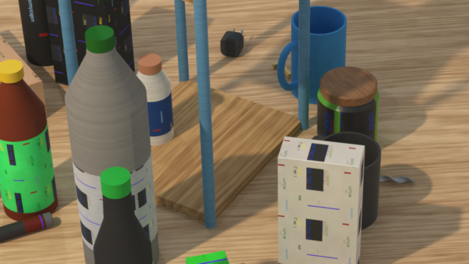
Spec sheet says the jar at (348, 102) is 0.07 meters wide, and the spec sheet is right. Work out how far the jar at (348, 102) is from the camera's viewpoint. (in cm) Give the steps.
Physical size ≈ 7.0 cm (given)
Endpoints: (317, 101), (378, 105)
Size in pixels = √((378 − 317)² + (105 − 101)²) = 61 px
Focal length ≈ 1290 px
Distance = focal length × physical size / size in pixels = 1290 × 7.0 / 61 = 148.0 cm
